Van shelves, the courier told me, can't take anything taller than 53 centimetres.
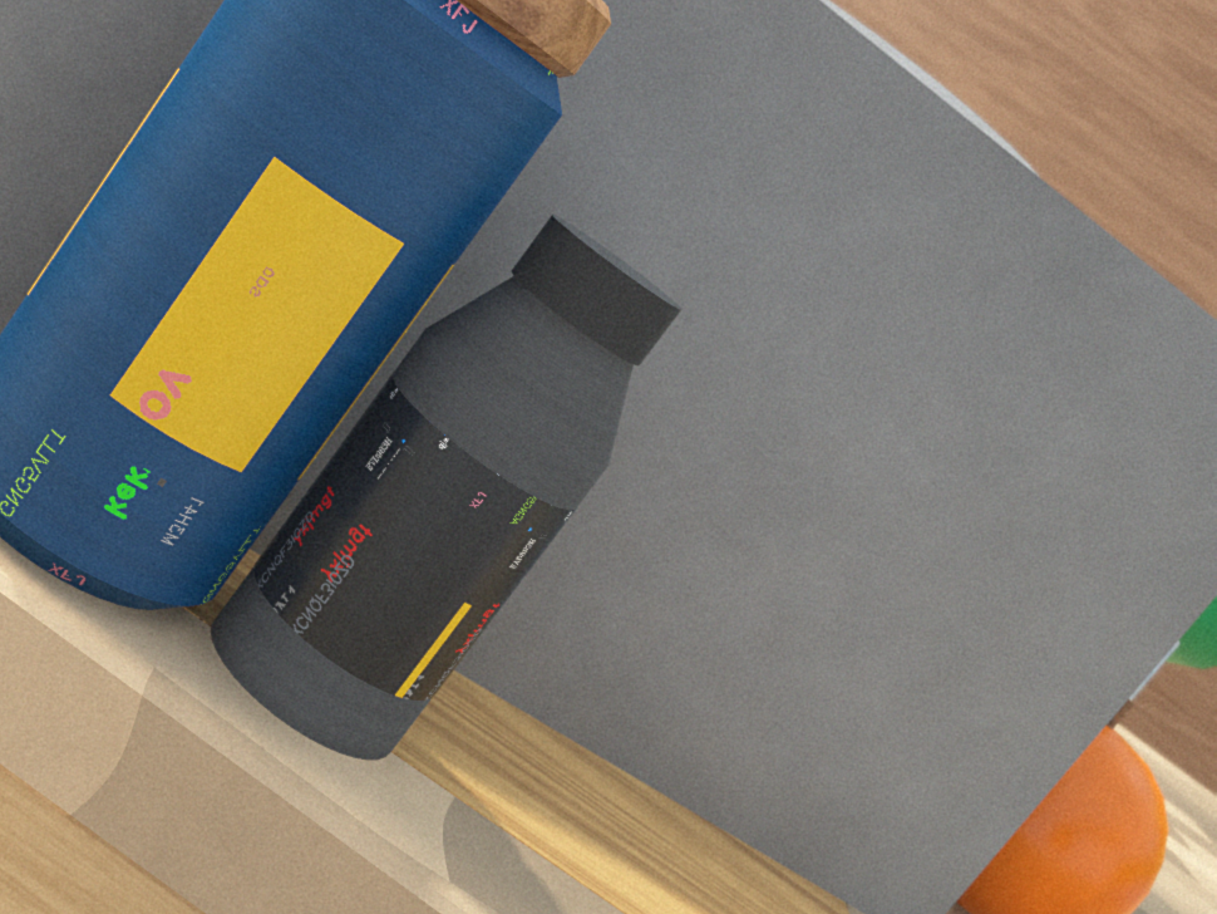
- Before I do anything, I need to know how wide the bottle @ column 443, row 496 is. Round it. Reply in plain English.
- The bottle @ column 443, row 496: about 4 centimetres.
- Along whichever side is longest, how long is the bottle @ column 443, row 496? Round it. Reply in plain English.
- Estimated 10 centimetres.
